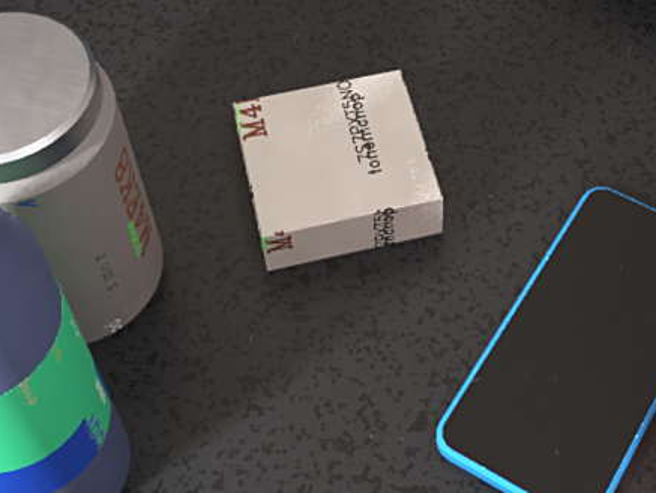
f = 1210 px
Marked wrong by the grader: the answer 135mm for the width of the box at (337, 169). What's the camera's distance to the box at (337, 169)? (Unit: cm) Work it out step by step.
Actual size ≈ 7.9 cm
Opposite edges: (249, 187), (425, 149)
Size in the image = sqrt((425 - 249)^2 + (187 - 149)^2) = 180 px
Depth = focal length * actual size / size in the image = 1210 * 7.9 / 180 = 53.1 cm
